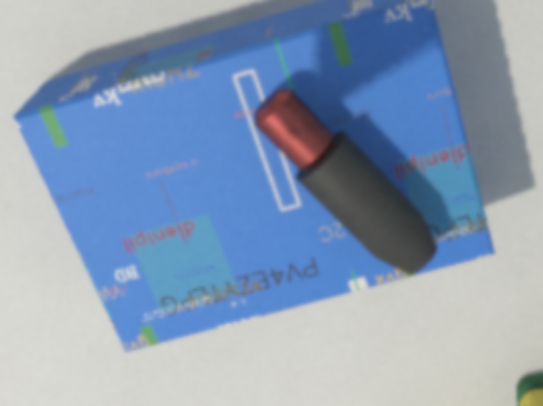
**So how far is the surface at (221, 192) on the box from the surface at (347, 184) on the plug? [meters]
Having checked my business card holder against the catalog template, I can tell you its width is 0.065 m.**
The distance is about 0.028 m.

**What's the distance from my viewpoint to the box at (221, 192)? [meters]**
About 0.195 m.

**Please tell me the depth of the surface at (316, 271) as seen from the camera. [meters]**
It's roughly 0.201 m from the lens.

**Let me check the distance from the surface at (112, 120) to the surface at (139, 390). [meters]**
Somewhere around 0.082 m.

